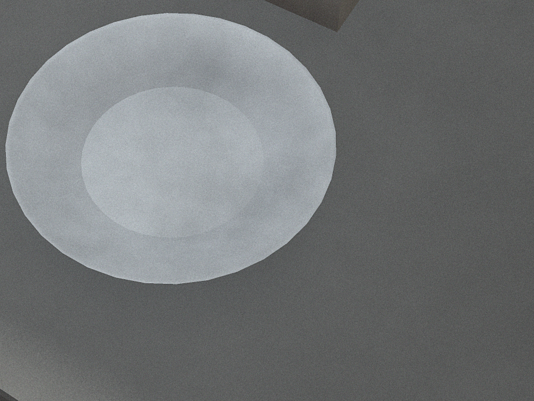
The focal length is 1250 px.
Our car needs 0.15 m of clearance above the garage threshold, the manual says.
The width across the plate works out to 0.18 m.
